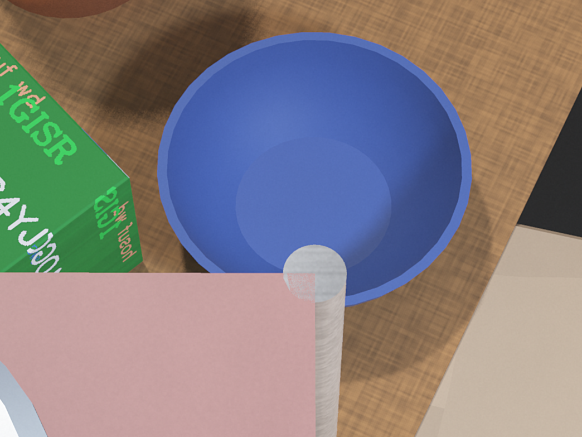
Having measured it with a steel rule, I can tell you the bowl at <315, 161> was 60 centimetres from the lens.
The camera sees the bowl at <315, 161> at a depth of 60 centimetres.
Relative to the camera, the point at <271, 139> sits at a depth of 60 centimetres.
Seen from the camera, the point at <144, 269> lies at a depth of 59 centimetres.
